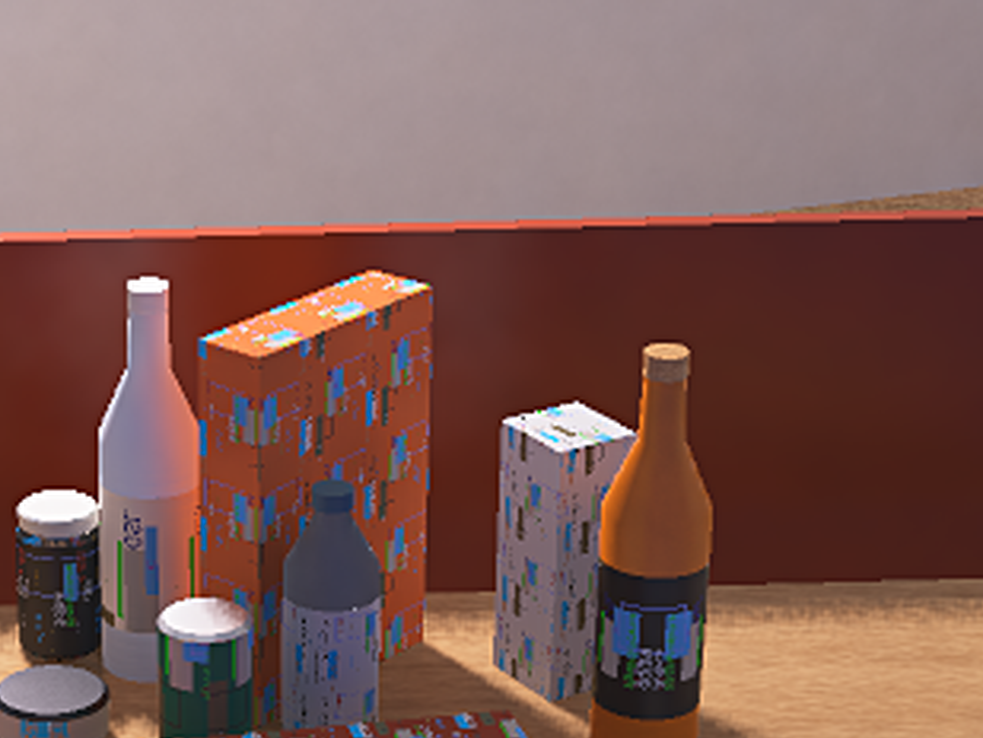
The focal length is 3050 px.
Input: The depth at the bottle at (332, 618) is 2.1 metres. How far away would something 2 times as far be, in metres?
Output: 4.2 metres
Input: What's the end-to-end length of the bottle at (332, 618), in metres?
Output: 0.17 metres
